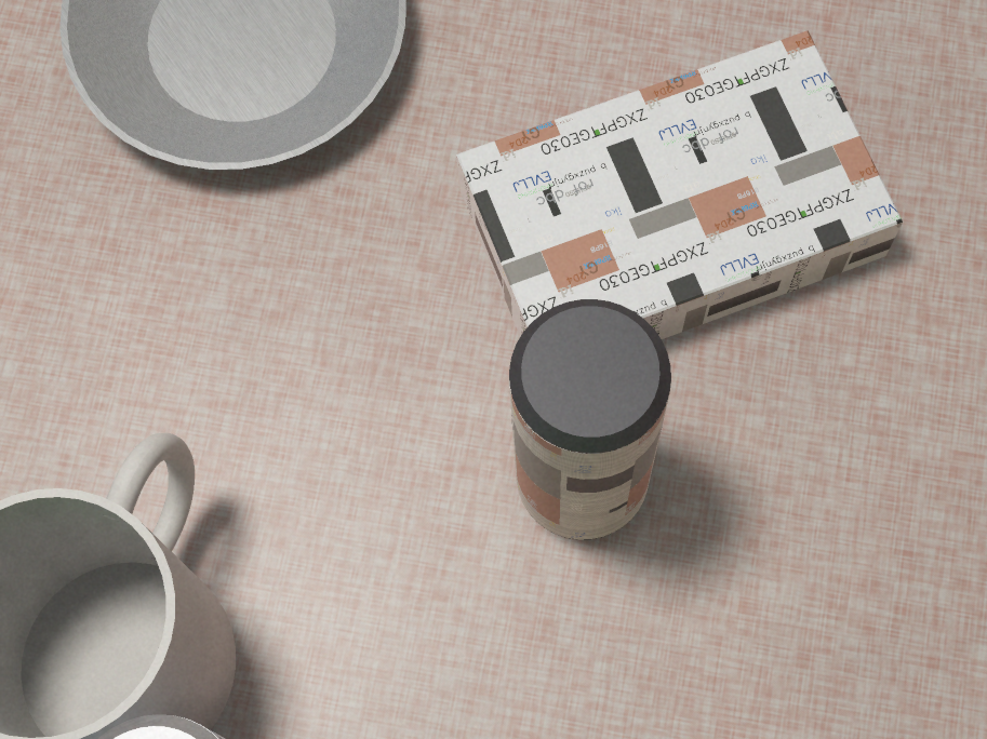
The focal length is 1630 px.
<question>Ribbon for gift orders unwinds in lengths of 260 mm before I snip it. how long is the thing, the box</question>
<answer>159 mm.</answer>
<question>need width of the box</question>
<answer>98 mm.</answer>
